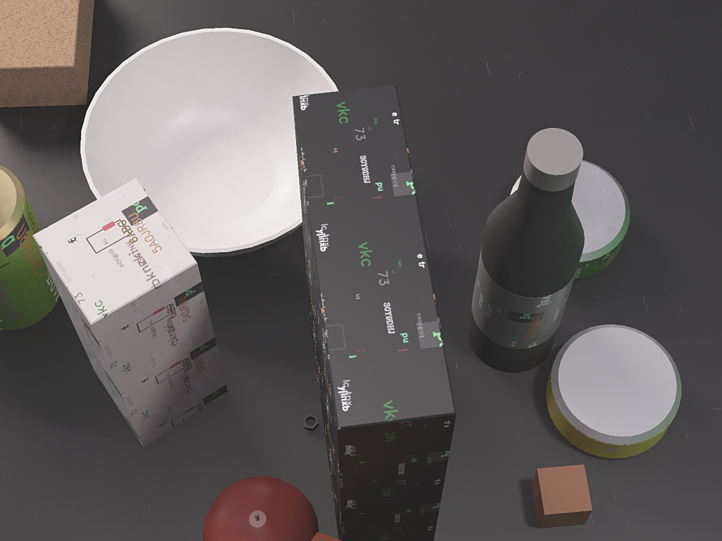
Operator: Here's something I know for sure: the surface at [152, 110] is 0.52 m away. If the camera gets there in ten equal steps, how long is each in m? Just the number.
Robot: 0.052
